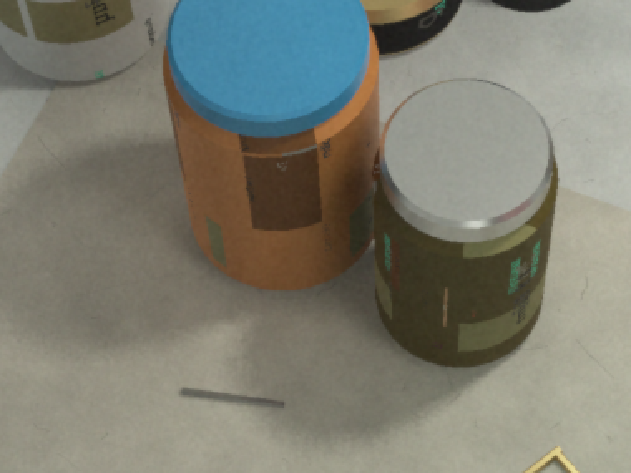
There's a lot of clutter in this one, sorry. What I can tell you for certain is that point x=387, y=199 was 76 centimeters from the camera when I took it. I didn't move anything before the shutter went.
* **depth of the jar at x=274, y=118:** 74 centimeters
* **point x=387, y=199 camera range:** 76 centimeters
